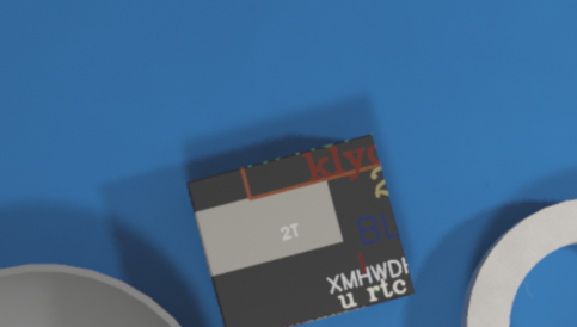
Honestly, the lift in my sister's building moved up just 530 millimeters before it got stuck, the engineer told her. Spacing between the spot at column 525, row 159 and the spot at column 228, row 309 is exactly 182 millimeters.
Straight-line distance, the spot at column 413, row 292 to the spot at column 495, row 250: 49 millimeters.
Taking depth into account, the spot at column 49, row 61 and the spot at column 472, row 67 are 226 millimeters apart.
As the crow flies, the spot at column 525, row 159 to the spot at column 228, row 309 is 182 millimeters.
